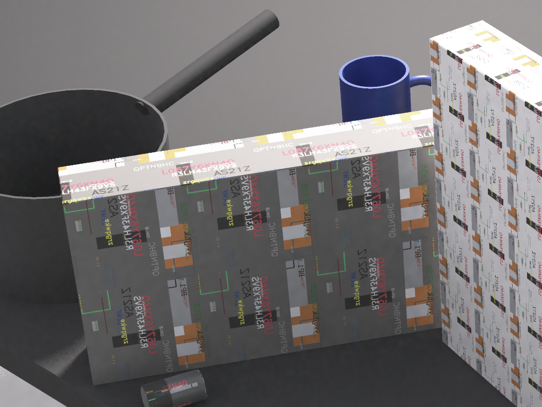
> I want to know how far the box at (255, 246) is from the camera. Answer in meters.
1.54 meters
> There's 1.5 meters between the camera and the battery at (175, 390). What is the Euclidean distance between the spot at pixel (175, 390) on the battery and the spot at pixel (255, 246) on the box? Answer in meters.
0.13 meters
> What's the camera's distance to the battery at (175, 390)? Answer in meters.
1.5 meters
